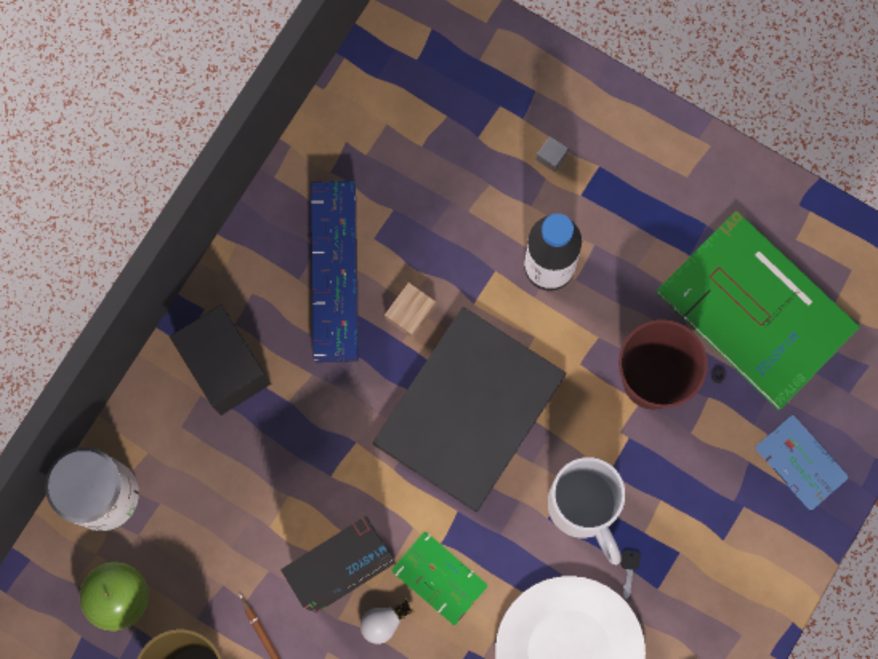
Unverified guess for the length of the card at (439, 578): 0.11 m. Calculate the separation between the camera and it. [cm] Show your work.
Physical size ≈ 8.5 cm
Edge pixels: (407, 550), (470, 605)
Size in pixels = √((470 - 407)² + (605 - 550)²) = 84 px
Focal length ≈ 1840 px
Depth = focal length · physical size / size in pixels = 1840 · 8.5 / 84 = 186.2 cm
